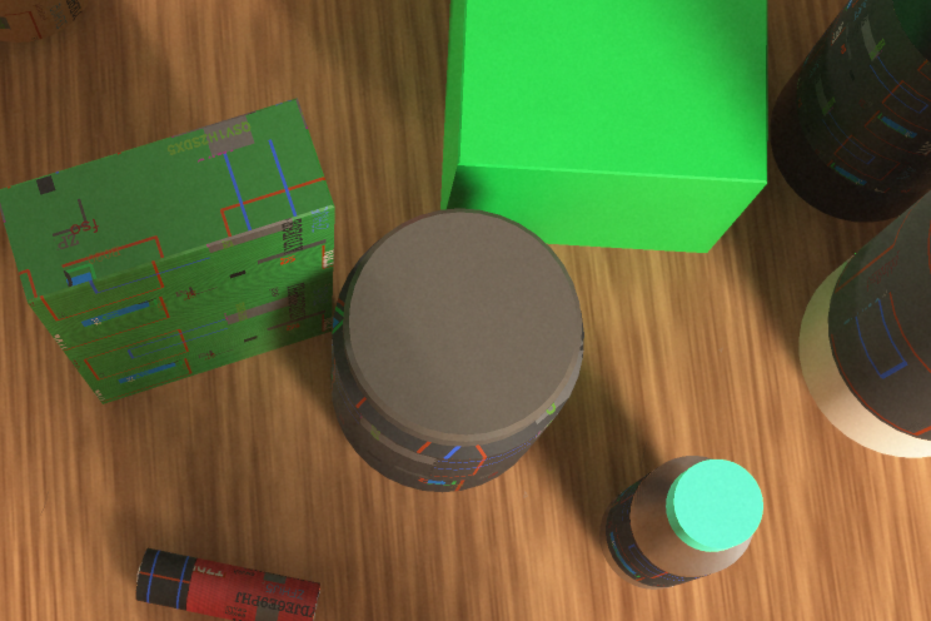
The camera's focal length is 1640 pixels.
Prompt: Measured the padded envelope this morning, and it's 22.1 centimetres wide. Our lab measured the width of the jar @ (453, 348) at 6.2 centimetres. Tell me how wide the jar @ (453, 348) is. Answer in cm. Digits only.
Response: 6.2

